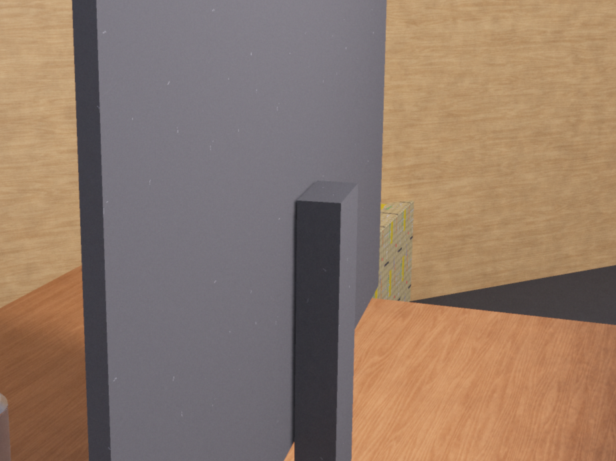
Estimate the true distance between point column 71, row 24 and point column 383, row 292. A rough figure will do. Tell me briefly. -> roughly 125 centimetres
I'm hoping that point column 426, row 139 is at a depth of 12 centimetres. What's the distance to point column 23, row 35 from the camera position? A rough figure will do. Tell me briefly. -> Maybe 310 centimetres.
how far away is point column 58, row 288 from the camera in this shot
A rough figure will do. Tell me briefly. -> Depth: 140 centimetres.
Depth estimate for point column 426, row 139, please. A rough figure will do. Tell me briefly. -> Depth: 386 centimetres.
